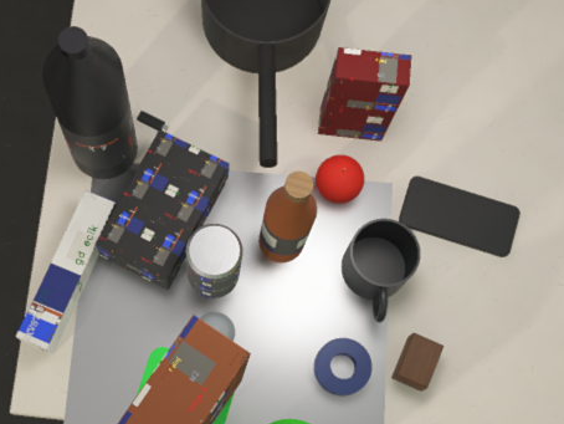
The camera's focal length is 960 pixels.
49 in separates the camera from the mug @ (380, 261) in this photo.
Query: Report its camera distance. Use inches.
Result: 49
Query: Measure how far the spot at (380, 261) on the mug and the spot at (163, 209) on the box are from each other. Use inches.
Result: 11.4
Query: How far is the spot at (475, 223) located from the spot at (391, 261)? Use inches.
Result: 4.8
